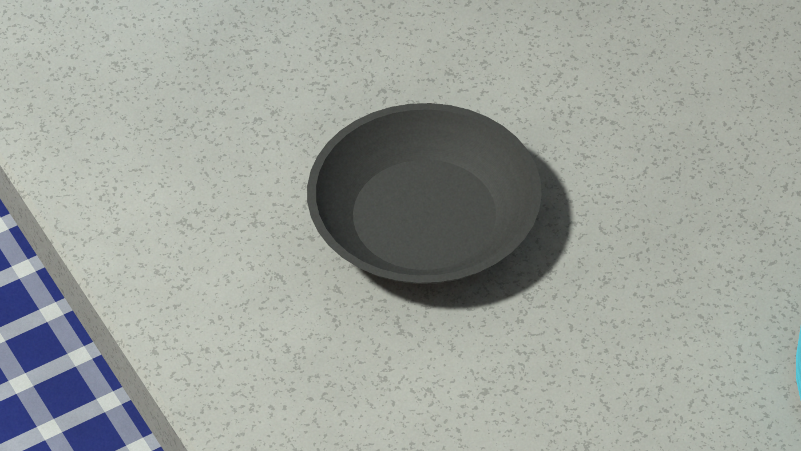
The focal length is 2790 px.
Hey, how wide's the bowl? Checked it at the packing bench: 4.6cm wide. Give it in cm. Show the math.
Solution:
Real size = 4.6 cm (as stated)
There's nothing to calculate: the width is 4.6 cm.
